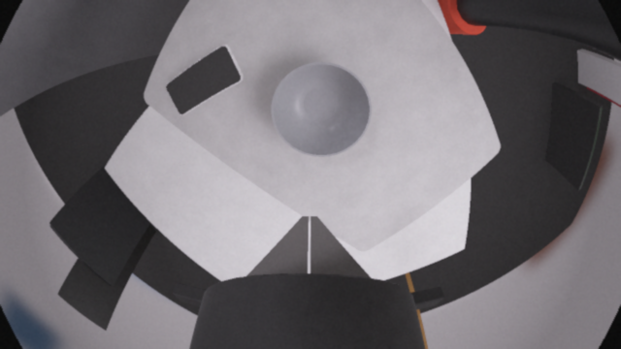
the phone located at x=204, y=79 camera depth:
284 millimeters.
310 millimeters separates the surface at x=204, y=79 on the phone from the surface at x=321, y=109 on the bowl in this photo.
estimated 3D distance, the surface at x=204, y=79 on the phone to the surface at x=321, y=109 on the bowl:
310 millimeters.
